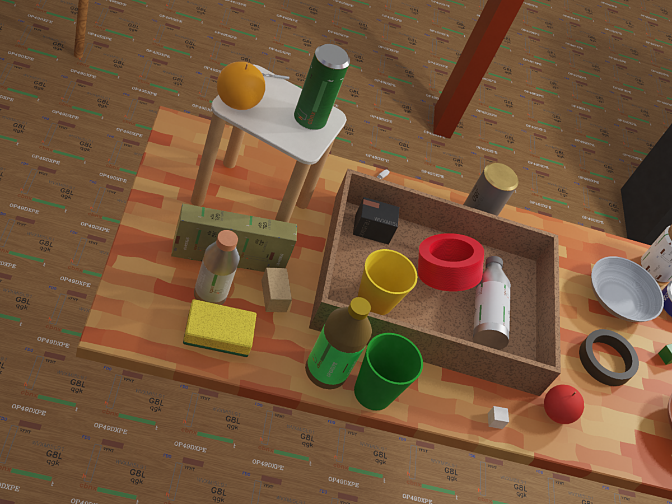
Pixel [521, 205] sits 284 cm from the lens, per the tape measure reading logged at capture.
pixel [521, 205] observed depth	284 cm
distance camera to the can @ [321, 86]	127 cm
